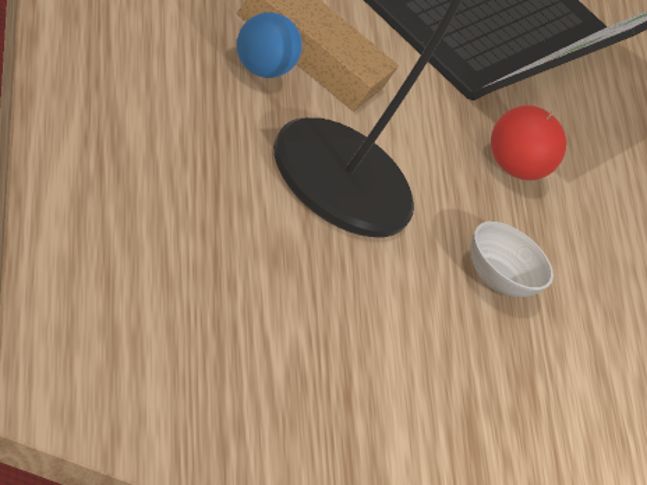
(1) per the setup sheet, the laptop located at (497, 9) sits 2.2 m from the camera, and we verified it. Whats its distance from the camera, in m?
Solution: 2.2
